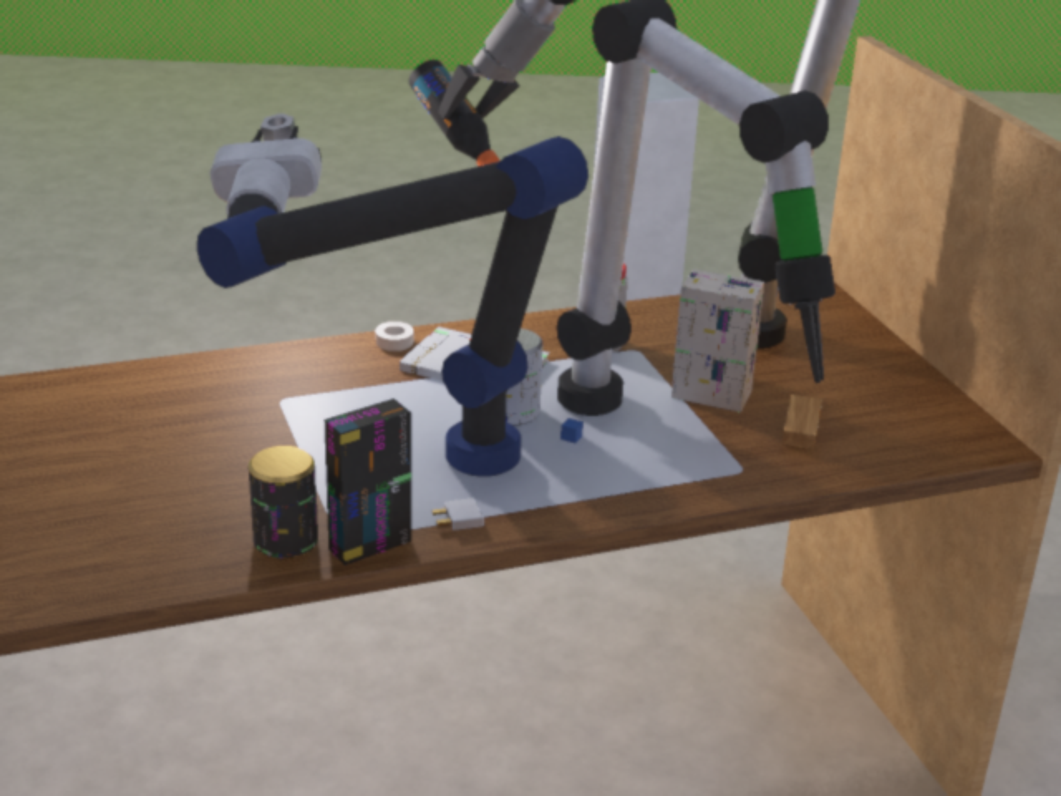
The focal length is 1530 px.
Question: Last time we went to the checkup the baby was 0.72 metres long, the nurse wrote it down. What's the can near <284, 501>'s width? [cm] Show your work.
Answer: Depth ≈ 170.3 cm
Edges: (251, 503), (316, 501)
Size in the image = √((316 - 251)² + (503 - 501)²) = 65 px
Physical size = depth × size in the image / focal length = 170.3 × 65 / 1530 = 7.2 cm
